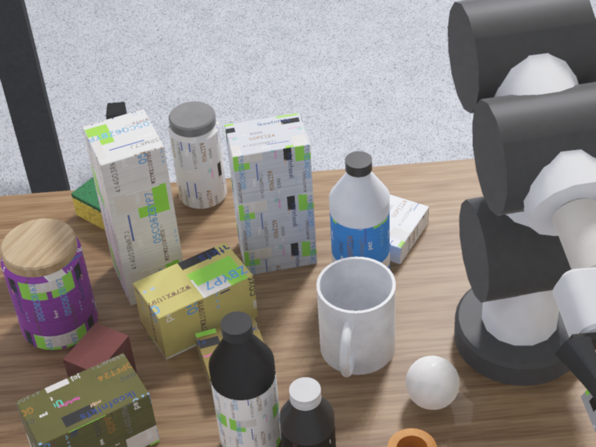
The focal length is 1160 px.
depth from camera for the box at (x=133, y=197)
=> 1277 mm
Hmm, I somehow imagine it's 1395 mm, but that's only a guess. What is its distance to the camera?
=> 1277 mm
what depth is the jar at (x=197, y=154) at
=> 1432 mm
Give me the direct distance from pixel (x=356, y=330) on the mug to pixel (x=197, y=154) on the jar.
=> 337 mm
